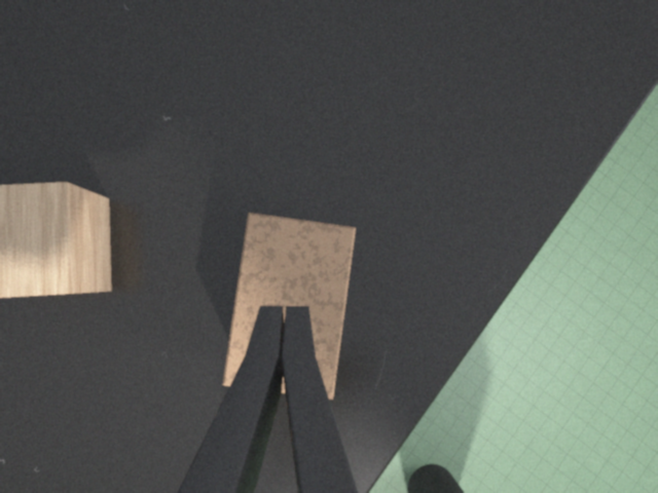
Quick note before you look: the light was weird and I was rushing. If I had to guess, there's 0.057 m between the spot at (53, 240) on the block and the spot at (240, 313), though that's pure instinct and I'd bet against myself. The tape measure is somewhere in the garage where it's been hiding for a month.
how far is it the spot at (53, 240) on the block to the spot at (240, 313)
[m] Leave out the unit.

0.077

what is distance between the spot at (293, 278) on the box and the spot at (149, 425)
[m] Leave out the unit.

0.104

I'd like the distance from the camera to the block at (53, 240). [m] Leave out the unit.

0.181

